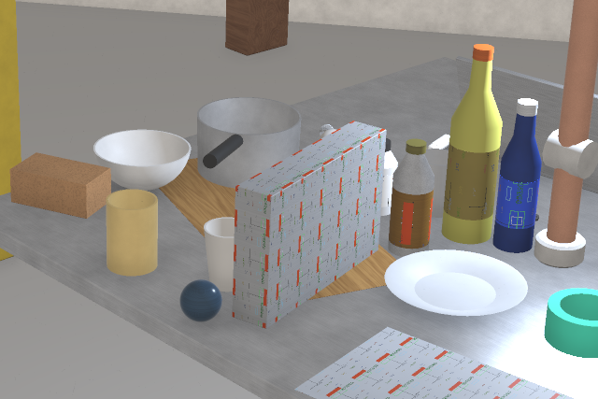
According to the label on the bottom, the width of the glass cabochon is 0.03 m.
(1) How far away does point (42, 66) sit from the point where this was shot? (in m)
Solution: 4.97
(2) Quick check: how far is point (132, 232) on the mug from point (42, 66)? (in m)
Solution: 2.93
